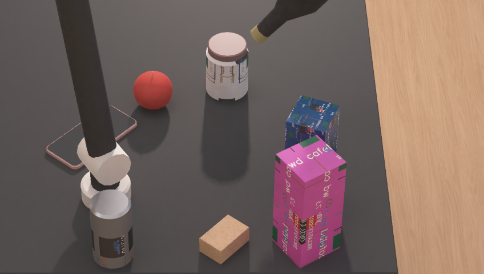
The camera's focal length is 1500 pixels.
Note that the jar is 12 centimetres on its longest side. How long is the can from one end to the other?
13 centimetres.
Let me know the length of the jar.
12 centimetres.
